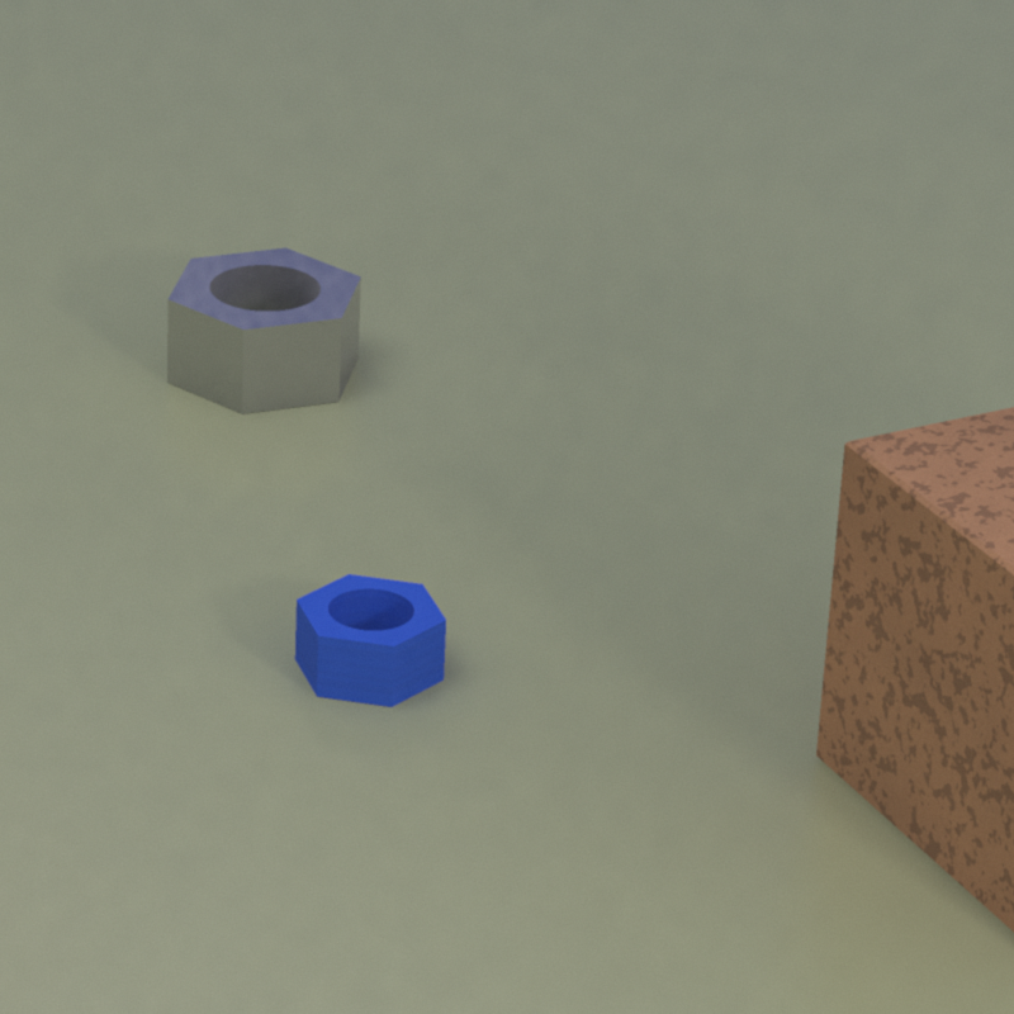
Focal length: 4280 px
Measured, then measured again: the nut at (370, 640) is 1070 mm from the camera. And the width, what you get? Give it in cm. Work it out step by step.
Depth = 107.0 cm (given)
Edges: (296, 635), (444, 645)
Apparent size = sqrt((444 - 296)^2 + (645 - 635)^2) = 148 px
True size = depth * apparent size / focal length = 107.0 * 148 / 4280 = 3.7 cm
